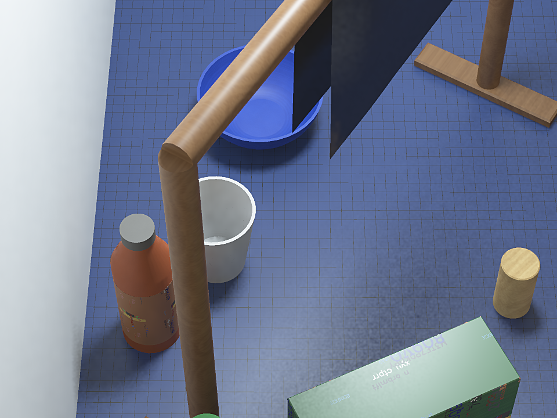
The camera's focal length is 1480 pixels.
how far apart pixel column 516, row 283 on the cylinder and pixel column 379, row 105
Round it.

~29 cm

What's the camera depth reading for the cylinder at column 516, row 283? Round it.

134 cm.

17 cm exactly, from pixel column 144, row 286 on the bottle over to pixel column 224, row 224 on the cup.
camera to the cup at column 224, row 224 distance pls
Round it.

142 cm.

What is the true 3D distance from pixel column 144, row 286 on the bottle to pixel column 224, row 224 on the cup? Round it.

It's 17 cm, as stated.

